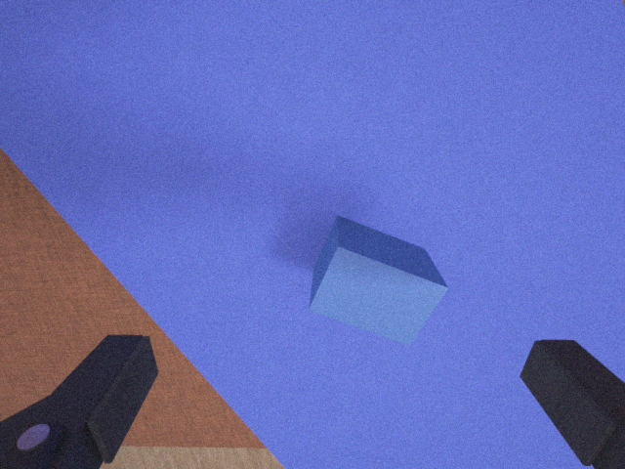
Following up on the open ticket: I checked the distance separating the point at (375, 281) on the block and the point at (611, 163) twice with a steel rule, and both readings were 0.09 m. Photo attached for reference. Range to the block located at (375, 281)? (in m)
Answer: about 0.1 m
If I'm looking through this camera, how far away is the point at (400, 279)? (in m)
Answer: about 0.1 m
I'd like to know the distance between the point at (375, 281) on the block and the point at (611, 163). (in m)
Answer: 0.09 m
